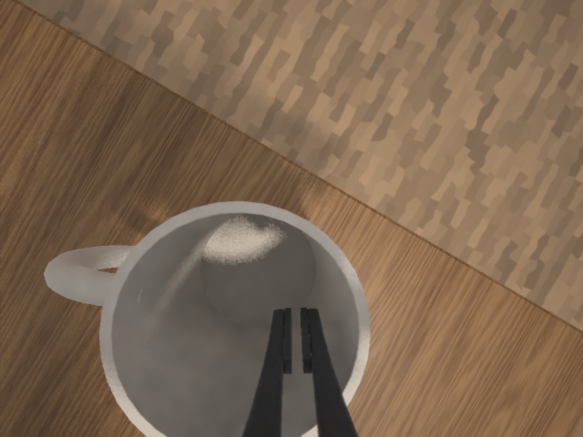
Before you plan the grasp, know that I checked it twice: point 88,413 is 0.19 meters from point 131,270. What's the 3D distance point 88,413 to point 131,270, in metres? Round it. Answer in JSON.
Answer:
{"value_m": 0.19}
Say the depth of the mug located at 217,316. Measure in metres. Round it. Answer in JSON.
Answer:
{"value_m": 0.19}
